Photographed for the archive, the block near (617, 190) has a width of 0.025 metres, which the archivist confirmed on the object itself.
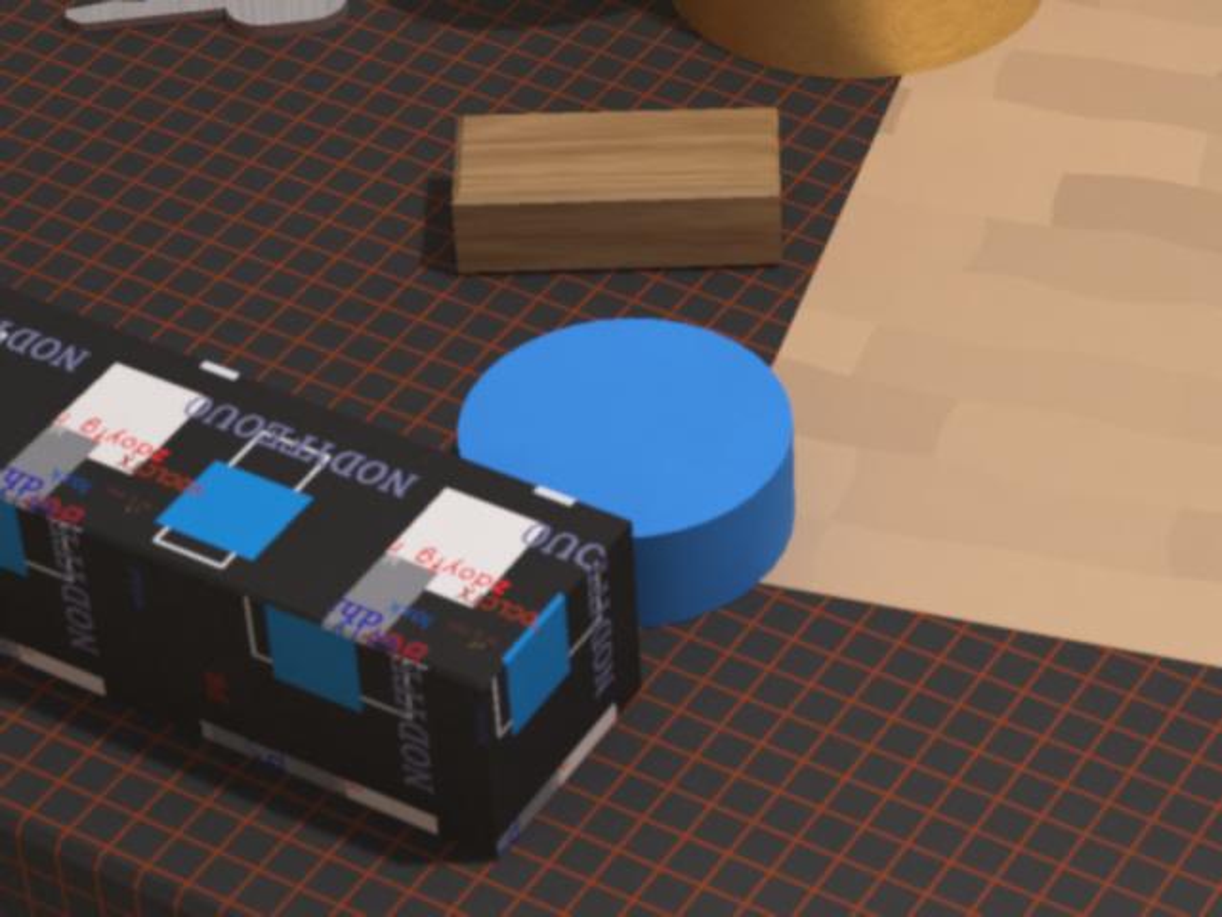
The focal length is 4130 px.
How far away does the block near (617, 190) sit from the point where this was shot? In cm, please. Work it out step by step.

Real span = 2.5 cm, as given
Opposite edges: (614, 113), (618, 268)
Span in pixels = sqrt((618 - 614)^2 + (268 - 113)^2) = 155 px
Distance = focal length * real span / span in pixels = 4130 * 2.5 / 155 = 66.6 cm
